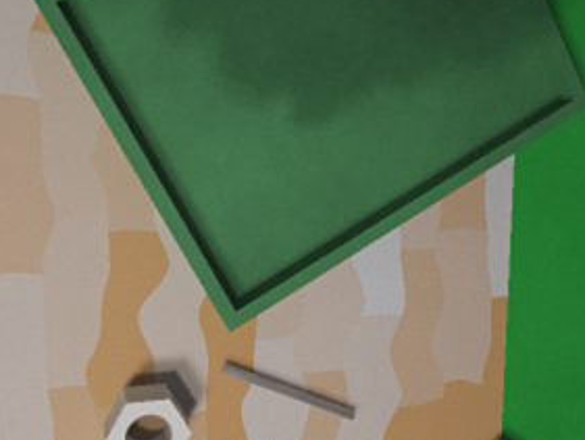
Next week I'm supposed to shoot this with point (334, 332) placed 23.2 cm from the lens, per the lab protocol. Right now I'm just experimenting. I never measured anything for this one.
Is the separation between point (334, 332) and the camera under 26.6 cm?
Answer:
No
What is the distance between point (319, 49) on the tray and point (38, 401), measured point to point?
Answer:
About 19.8 cm
